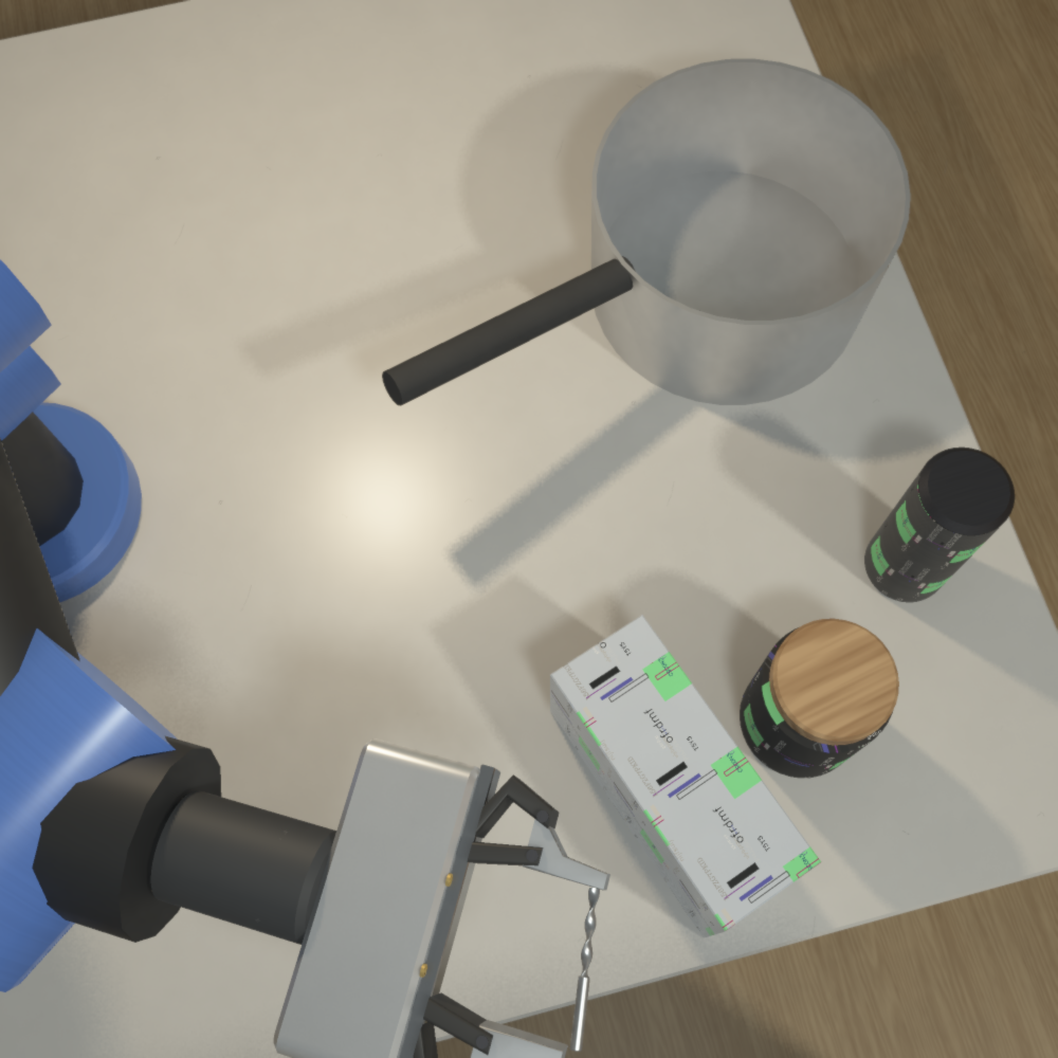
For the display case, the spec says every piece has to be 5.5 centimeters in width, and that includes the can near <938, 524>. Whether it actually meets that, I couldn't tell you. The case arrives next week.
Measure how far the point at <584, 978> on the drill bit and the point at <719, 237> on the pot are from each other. 58.5 centimeters
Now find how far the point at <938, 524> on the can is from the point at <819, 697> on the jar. 11.8 centimeters
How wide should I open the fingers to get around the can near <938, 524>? 5.2 centimeters
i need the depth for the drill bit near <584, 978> 46 centimeters
